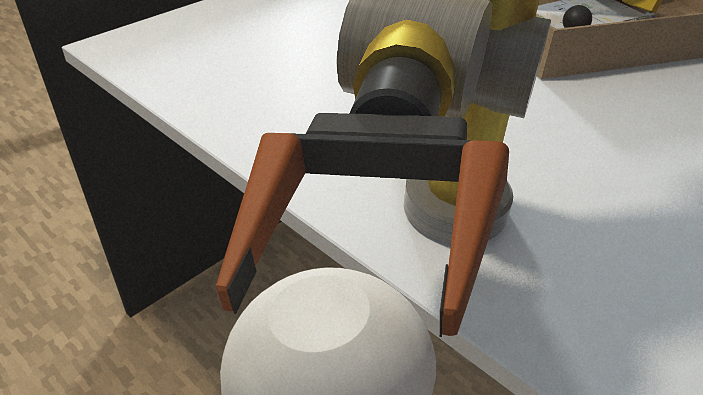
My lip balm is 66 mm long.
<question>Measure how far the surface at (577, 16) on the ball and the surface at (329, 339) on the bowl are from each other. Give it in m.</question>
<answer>~0.824 m.</answer>
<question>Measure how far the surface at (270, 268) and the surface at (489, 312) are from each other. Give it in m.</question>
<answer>~1.072 m.</answer>
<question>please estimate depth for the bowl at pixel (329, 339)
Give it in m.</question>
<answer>~0.207 m.</answer>
